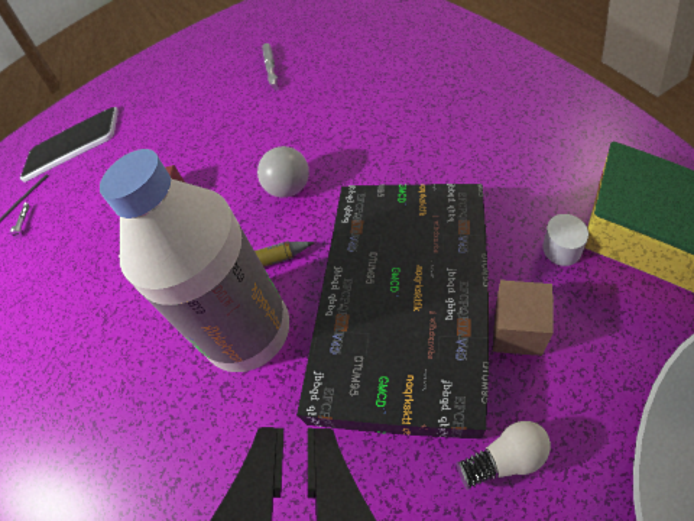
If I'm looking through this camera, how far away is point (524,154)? 34.3 cm
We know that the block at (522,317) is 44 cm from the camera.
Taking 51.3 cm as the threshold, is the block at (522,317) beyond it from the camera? no
